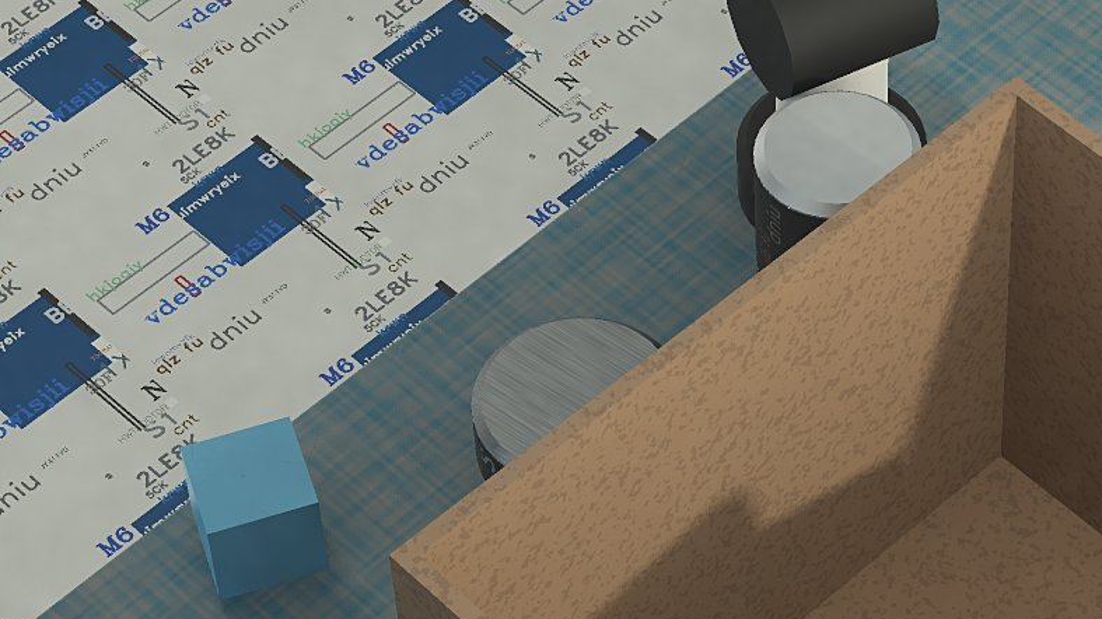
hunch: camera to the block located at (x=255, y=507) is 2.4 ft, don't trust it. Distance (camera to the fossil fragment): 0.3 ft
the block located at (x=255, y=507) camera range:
5.2 ft
